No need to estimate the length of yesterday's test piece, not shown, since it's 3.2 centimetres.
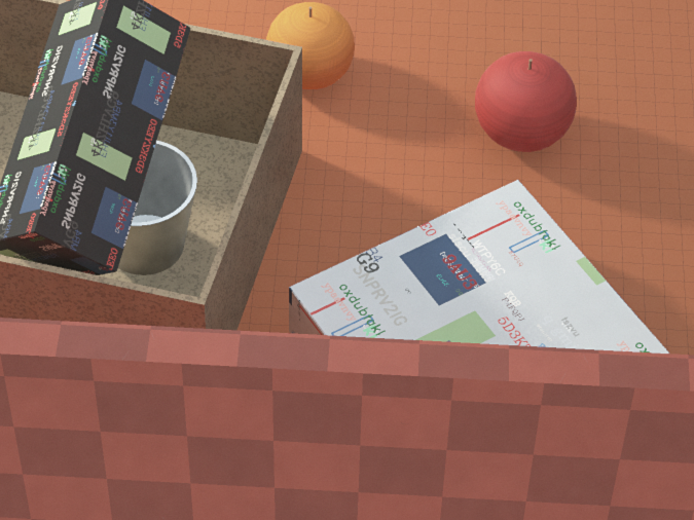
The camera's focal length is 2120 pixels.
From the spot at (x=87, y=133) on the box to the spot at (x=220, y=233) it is 19.4 centimetres.
